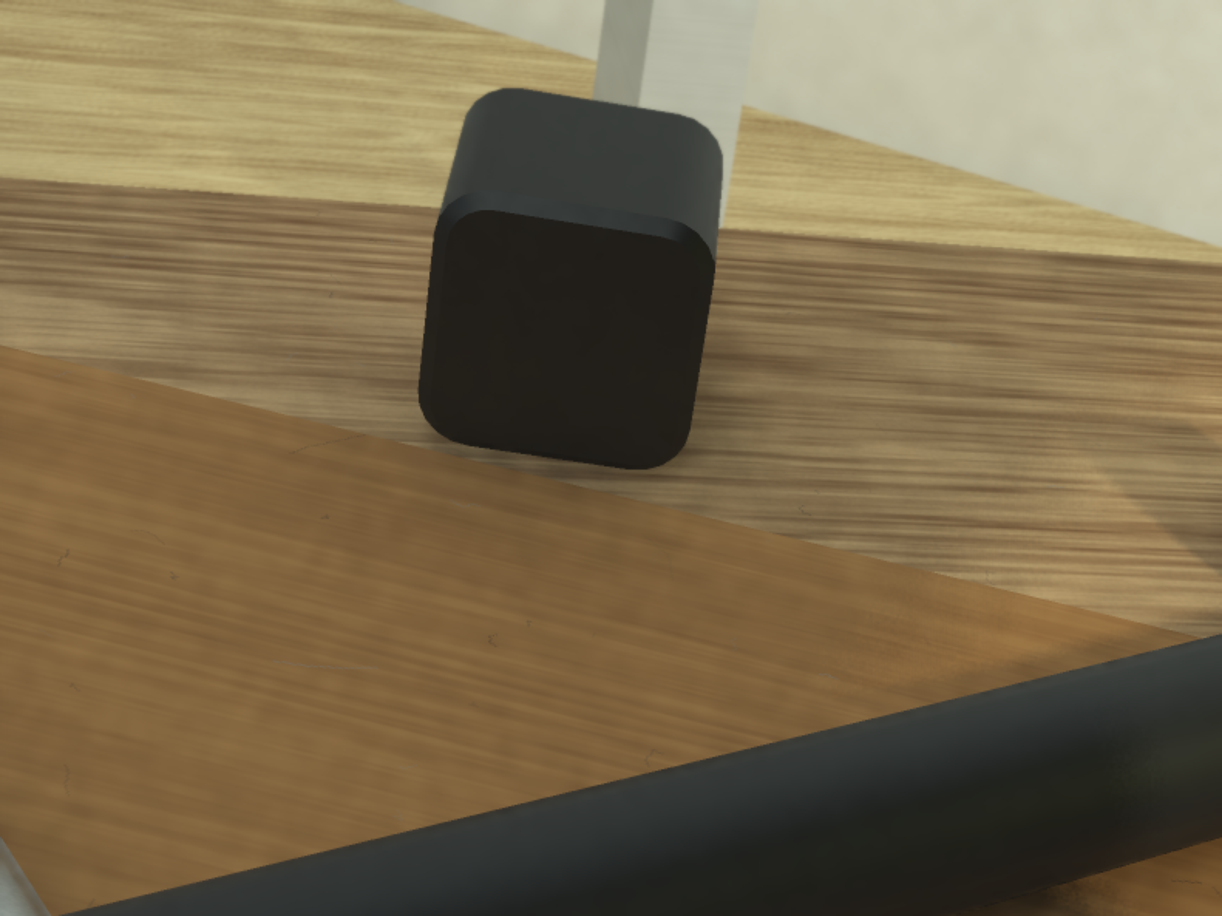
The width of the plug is 3.9 centimetres.
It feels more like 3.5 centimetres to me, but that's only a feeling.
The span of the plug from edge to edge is 3.9 centimetres.
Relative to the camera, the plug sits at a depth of 41 centimetres.
